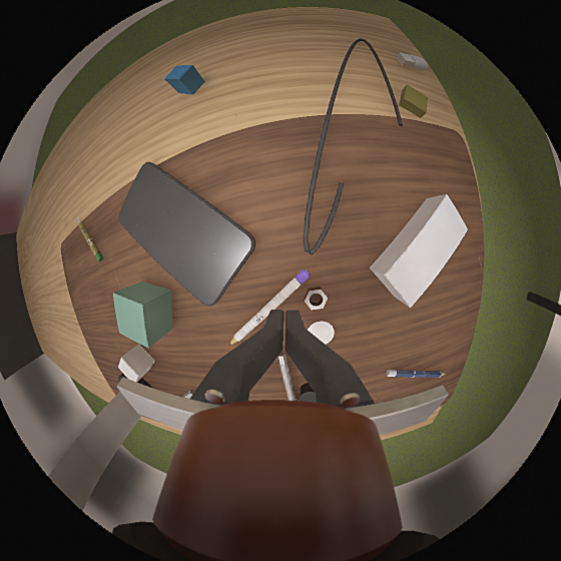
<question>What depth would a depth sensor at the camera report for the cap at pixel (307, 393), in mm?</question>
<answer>roughly 163 mm</answer>
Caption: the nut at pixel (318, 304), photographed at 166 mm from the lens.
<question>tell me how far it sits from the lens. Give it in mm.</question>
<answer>166 mm</answer>
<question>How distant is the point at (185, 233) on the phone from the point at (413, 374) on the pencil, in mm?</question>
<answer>roughly 298 mm</answer>
